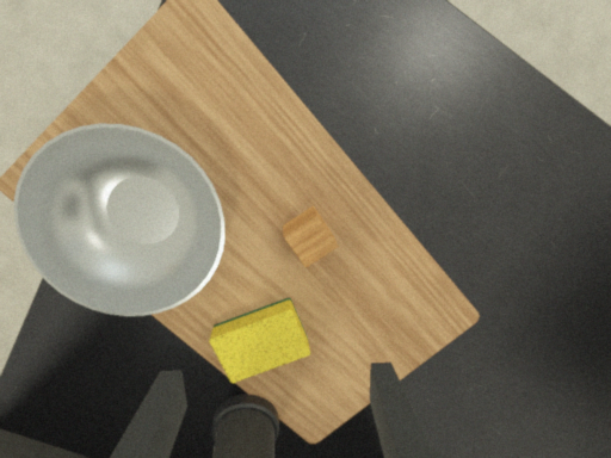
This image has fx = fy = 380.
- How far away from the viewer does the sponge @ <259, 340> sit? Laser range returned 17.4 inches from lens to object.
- 17.4 inches
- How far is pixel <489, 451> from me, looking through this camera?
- 22.7 inches
